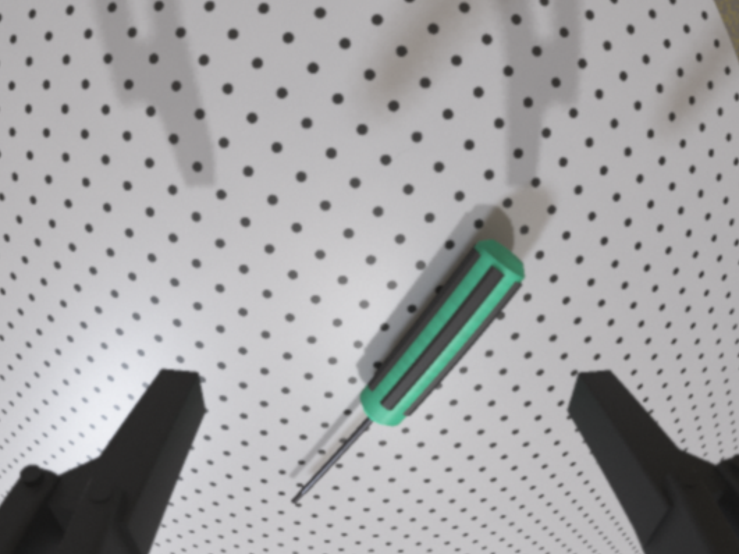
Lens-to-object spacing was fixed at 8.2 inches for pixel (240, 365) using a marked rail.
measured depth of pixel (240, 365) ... 8.2 inches
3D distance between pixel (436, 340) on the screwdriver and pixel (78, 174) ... 6.5 inches
